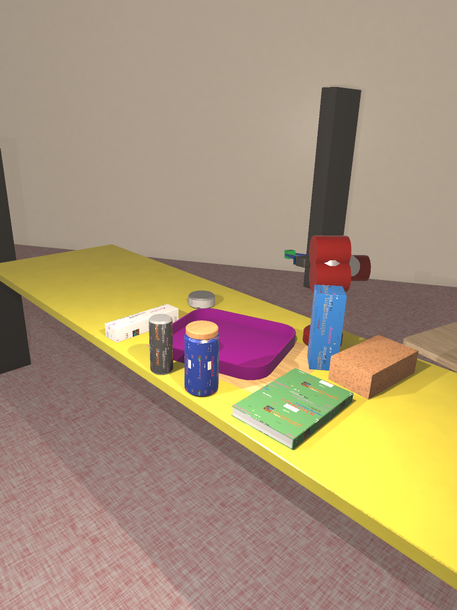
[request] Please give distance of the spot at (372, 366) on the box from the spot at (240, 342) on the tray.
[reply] Somewhere around 36.1 centimeters.
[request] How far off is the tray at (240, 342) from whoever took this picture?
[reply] Close to 124 centimeters.
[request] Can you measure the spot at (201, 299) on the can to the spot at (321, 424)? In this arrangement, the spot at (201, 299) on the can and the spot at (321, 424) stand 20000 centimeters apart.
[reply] I think there's been a mix-up: it looks like 64.9 centimeters, not 20000 centimeters.
